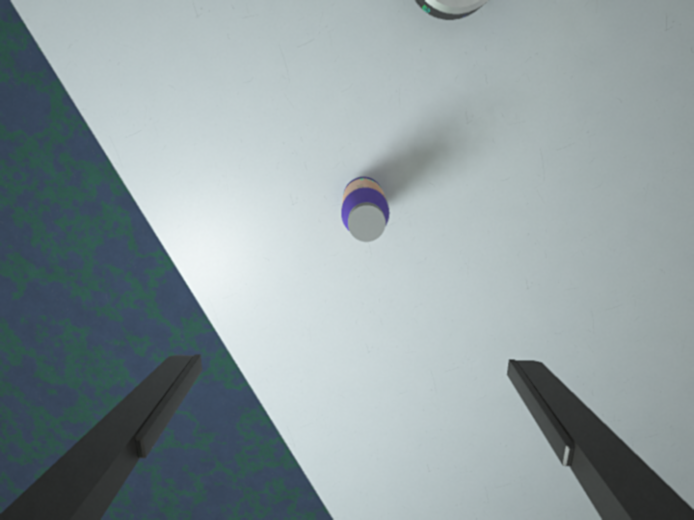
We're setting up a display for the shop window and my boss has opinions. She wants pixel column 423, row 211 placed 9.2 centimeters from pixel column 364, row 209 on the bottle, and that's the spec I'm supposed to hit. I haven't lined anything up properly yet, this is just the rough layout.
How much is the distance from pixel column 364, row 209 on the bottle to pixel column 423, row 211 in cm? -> 14.5
